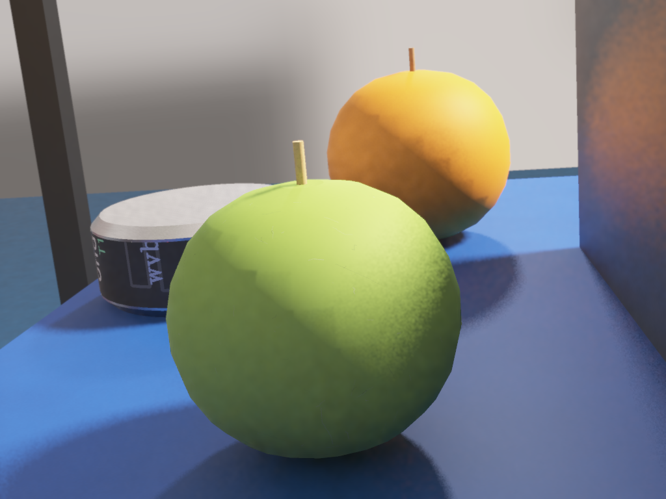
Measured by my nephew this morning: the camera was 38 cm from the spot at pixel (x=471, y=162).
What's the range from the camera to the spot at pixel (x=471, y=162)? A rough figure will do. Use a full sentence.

Seen from the camera, the spot at pixel (x=471, y=162) lies at a depth of 38 cm.

